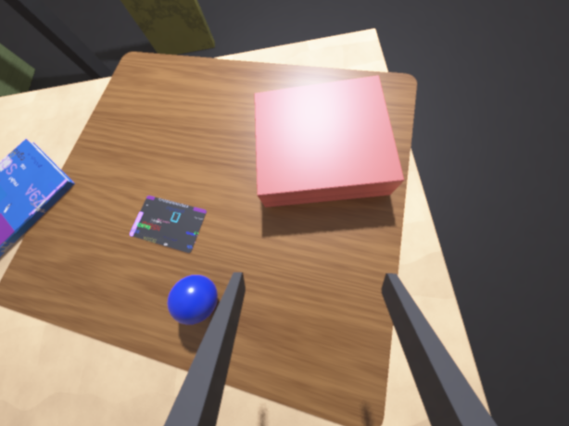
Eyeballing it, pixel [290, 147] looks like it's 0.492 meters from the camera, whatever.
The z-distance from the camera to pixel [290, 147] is 0.233 meters.
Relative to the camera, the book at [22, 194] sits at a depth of 0.302 meters.
